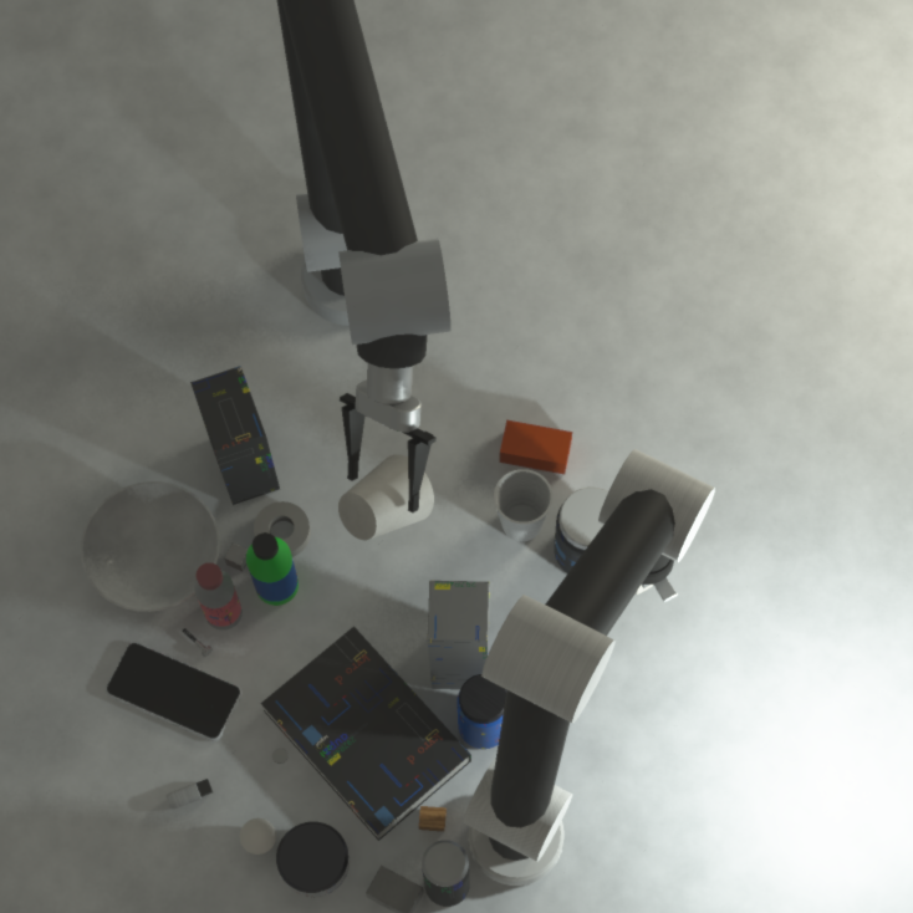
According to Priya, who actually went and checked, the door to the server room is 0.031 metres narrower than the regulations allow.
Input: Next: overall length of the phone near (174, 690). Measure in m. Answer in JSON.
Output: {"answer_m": 0.15}
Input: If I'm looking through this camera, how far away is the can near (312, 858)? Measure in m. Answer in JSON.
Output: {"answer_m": 2.3}
